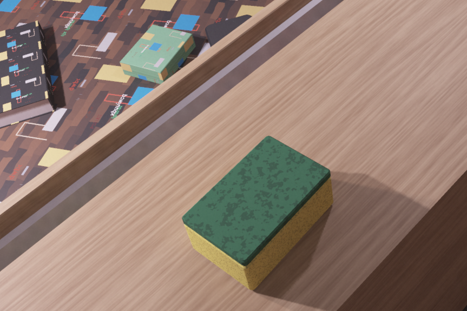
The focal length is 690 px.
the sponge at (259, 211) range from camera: 43.2 cm.
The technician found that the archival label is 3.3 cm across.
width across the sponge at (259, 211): 6.4 cm.
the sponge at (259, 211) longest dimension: 9.2 cm.
